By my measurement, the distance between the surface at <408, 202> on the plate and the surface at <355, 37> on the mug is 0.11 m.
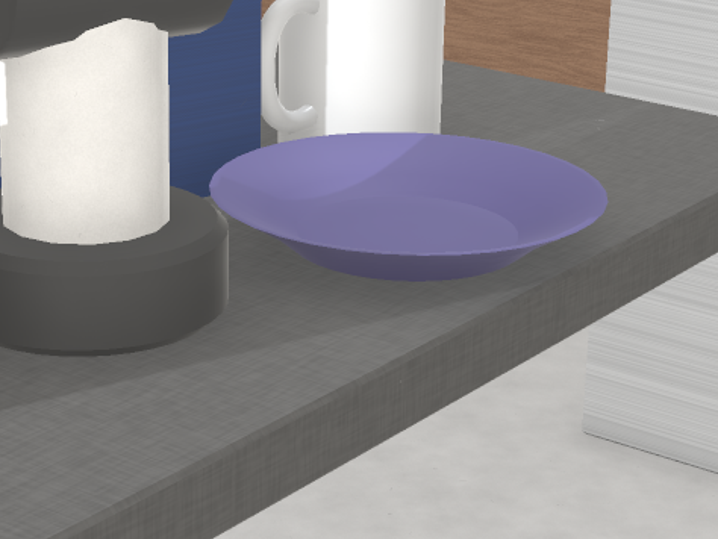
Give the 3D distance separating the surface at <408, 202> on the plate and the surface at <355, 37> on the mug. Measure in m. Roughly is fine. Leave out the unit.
0.11
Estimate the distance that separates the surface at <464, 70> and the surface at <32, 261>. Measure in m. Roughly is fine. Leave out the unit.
0.58
